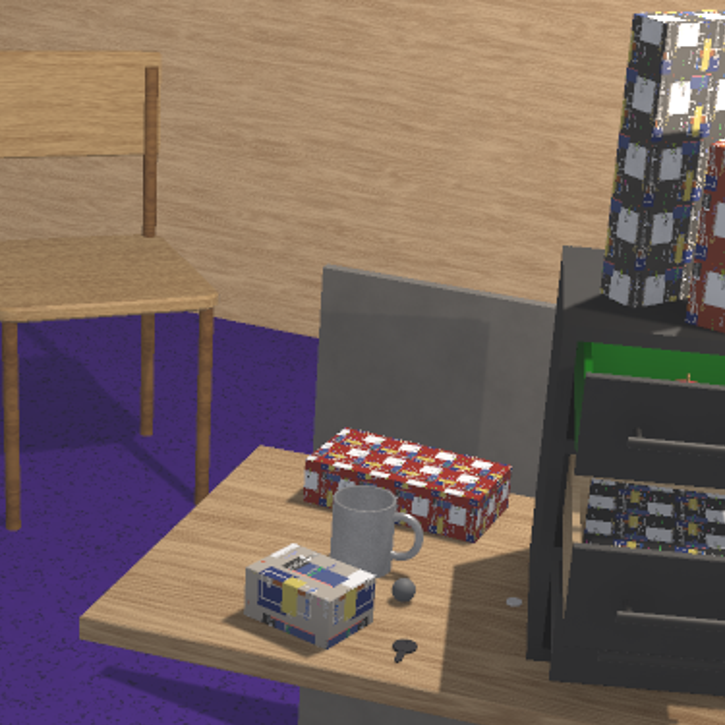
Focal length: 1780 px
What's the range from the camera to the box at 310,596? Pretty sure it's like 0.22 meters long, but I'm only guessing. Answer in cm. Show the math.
True span ≈ 14.9 cm
Edges: (247, 571), (372, 621)
Apparent span = √((372 − 247)² + (621 − 571)²) = 135 px
Depth = focal length × true span ÷ apparent span = 1780 × 14.9 ÷ 135 = 196.5 cm
